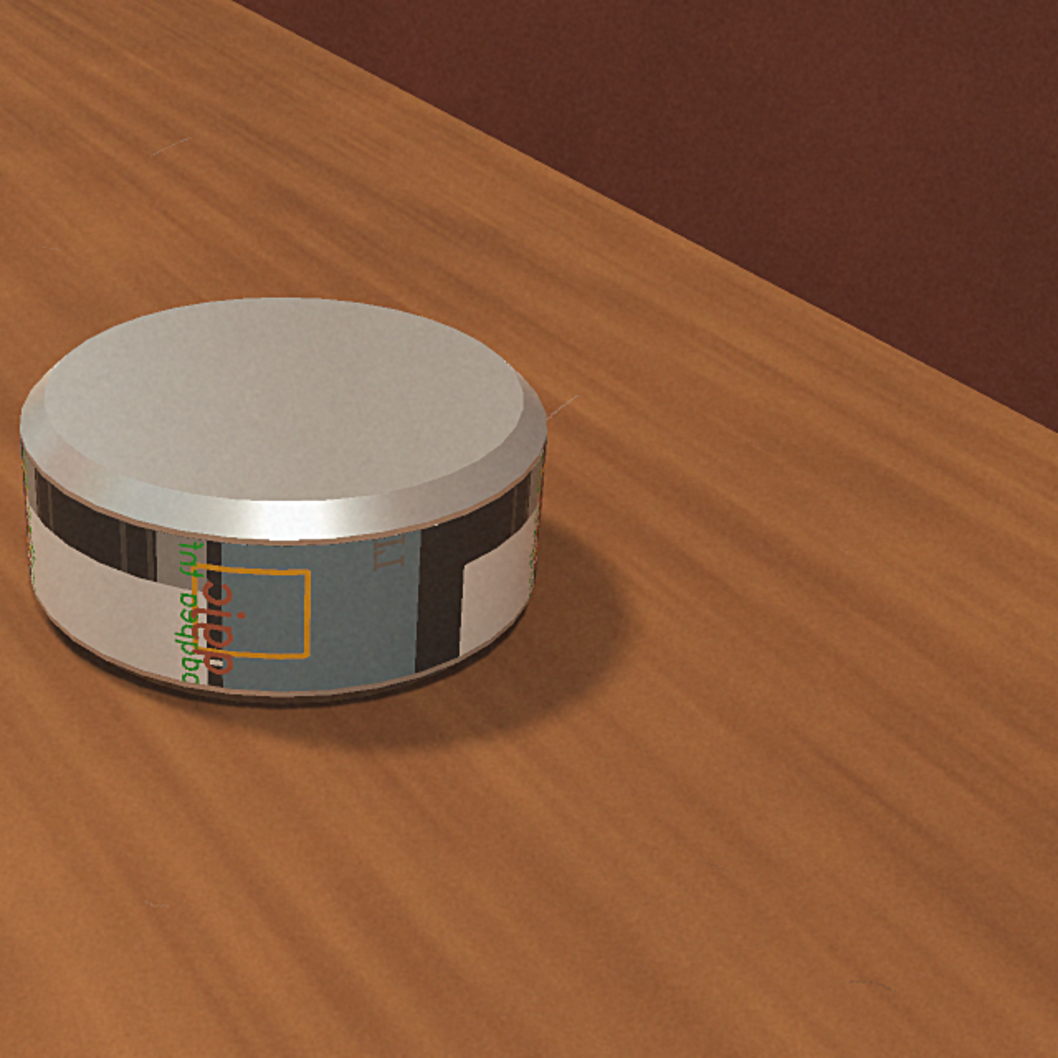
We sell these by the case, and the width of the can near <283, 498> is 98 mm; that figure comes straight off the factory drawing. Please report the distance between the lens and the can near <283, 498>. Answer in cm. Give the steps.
Physical size ~ 9.8 cm (from the question)
Edge pixels: (23, 500), (541, 500)
Apparent size = 541 - 23 = 518 px
Focal length ~ 1960 px
Depth = focal length * physical size / apparent size = 1960 * 9.8 / 518 = 37.1 cm
